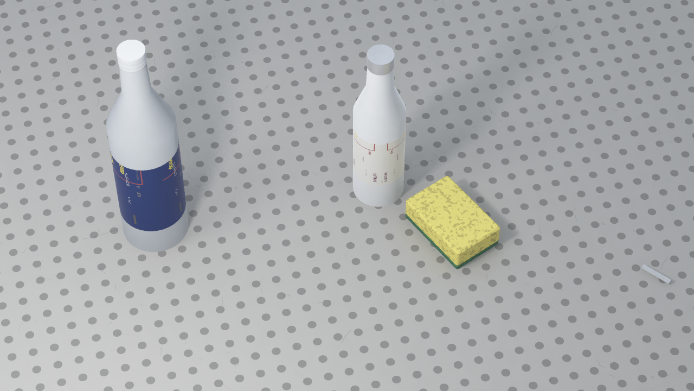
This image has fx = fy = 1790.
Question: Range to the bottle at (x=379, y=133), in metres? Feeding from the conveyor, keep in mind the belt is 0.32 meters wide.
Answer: 2 meters

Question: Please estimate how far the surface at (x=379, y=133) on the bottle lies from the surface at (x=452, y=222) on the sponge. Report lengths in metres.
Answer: 0.14 meters

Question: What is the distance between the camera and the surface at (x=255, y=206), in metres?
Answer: 2.11 meters

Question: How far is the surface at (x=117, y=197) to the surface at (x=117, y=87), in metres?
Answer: 0.24 meters

